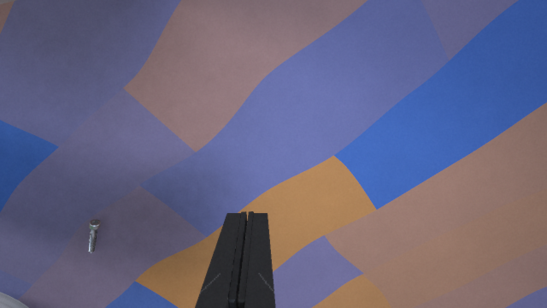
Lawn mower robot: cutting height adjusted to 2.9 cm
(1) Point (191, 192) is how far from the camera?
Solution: 17.6 cm.
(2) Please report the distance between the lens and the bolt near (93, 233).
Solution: 18.5 cm.
